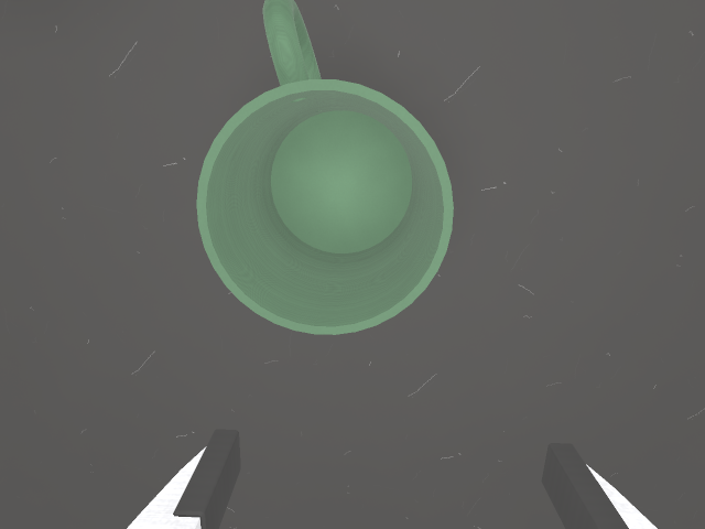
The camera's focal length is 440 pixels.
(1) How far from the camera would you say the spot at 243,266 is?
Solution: 6.3 inches
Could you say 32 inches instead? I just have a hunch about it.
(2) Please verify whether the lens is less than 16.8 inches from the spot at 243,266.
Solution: Yes
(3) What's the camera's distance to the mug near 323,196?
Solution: 9.3 inches
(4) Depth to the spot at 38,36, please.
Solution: 8.7 inches
